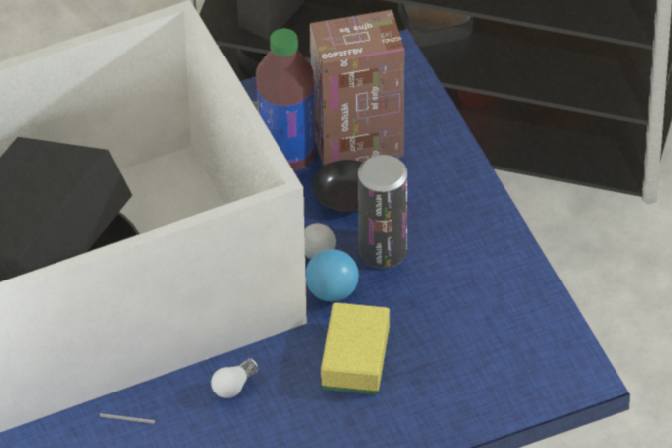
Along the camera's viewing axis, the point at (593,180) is 5.7 m out.
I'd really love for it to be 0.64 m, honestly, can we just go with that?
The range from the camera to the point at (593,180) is 5.7 m.
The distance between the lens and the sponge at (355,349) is 4.29 m.
